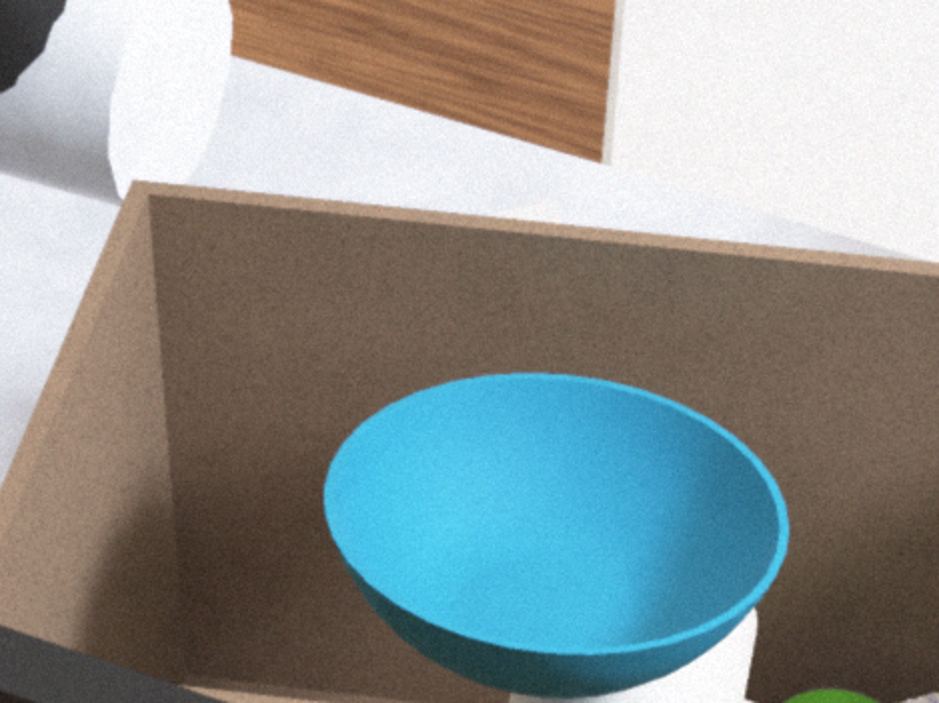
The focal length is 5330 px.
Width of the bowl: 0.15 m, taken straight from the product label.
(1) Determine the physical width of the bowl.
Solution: 0.15 m
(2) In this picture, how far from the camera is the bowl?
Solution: Around 1.82 m
